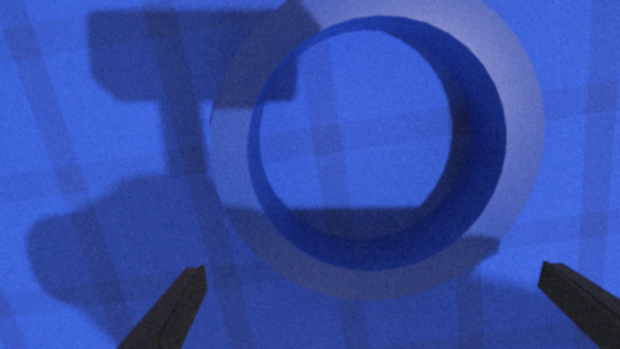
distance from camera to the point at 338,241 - 0.125 meters
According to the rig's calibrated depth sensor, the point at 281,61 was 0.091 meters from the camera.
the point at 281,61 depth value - 0.091 meters
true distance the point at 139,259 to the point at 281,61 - 0.098 meters
